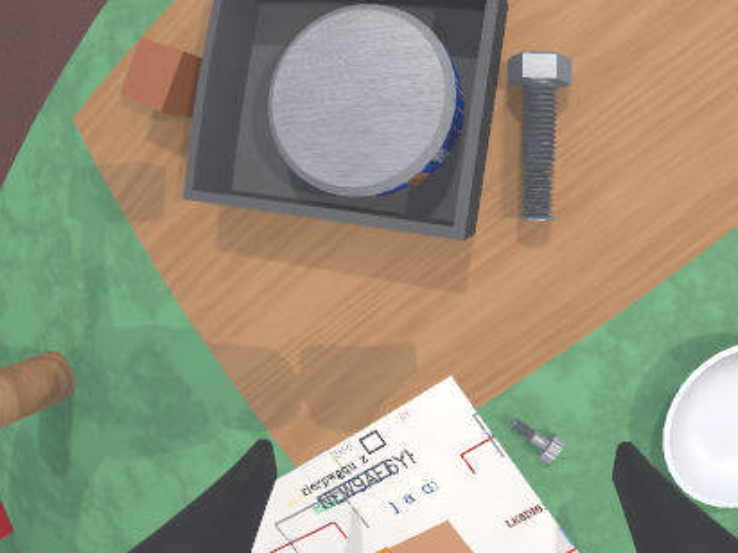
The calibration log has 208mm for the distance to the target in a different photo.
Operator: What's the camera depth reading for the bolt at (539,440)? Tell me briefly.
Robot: Roughly 256mm.
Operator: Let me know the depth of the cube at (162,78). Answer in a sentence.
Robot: The cube at (162,78) sits about 265mm away.
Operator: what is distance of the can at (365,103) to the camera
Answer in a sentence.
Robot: I'd say 230mm.
